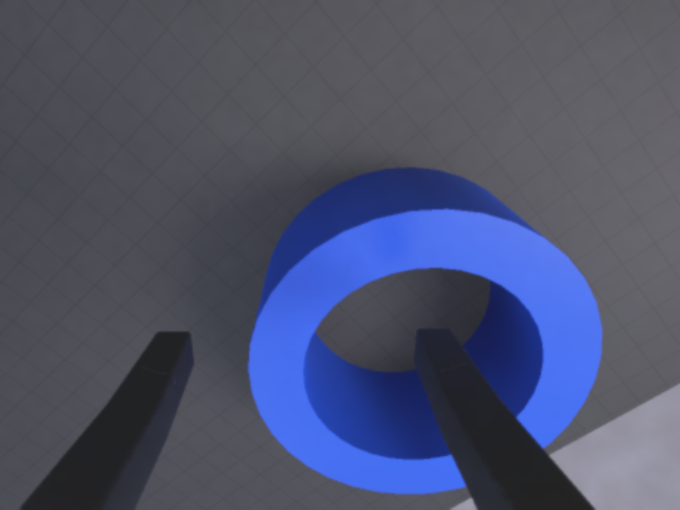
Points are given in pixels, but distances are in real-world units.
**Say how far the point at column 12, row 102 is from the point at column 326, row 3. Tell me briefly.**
Just about 11 cm.

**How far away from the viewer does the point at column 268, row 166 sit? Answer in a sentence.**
I'd say 17 cm.

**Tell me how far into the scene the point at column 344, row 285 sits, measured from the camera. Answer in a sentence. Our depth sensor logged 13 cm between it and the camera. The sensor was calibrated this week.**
The camera is 13 cm from the point at column 344, row 285.

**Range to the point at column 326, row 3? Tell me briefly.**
Depth: 14 cm.

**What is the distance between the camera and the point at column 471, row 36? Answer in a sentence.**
It's 15 cm away.

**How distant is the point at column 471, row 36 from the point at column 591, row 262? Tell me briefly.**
10 cm

